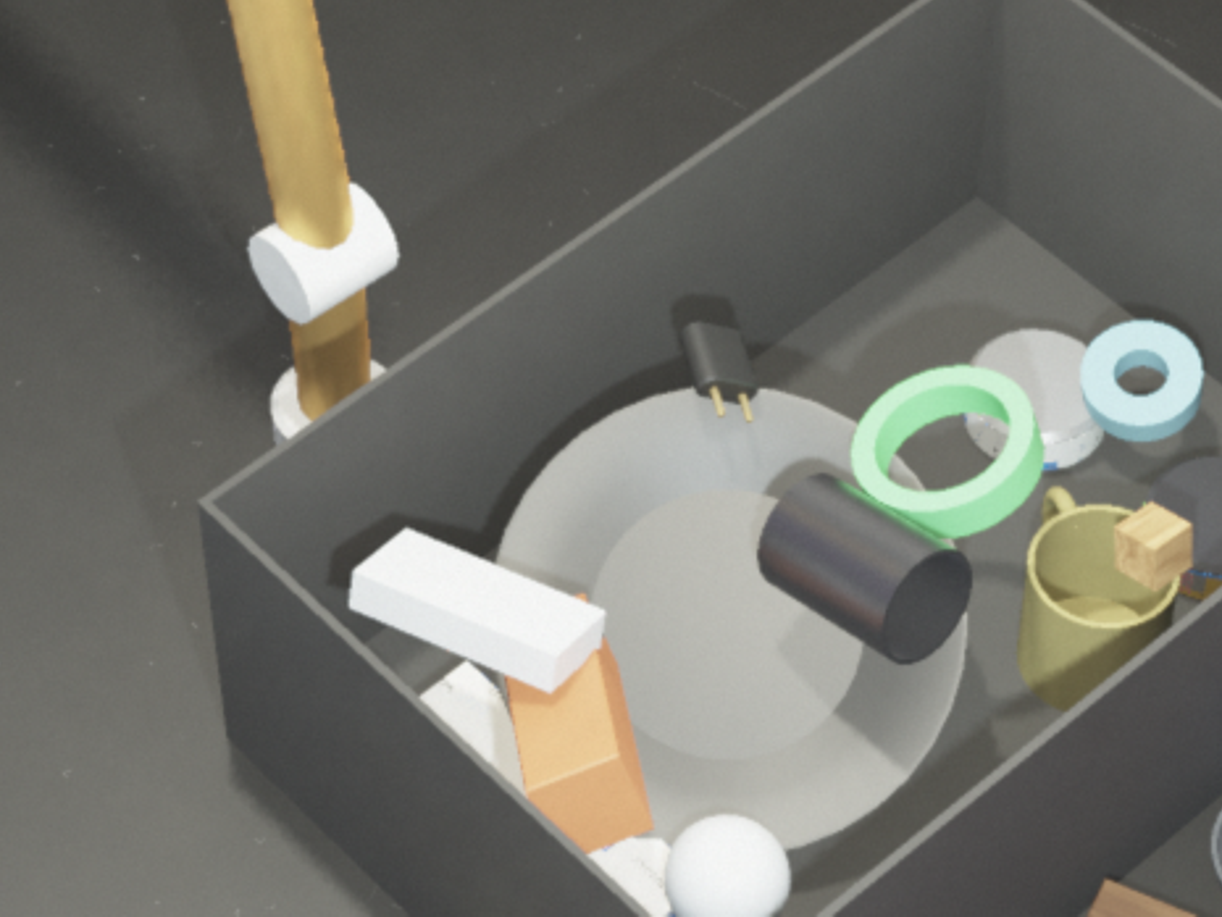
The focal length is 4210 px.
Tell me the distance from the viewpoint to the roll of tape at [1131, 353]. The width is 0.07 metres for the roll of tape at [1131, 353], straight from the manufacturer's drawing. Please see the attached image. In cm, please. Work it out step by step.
Actual size ~ 7.0 cm (your figure)
Endpoints: (1084, 387), (1199, 375)
Apparent size = sqrt((1199 - 1084)**2 + (387 - 375)**2) = 116 px
Distance from the camera = focal length * actual size / apparent size = 4210 * 7.0 / 116 = 254.1 cm
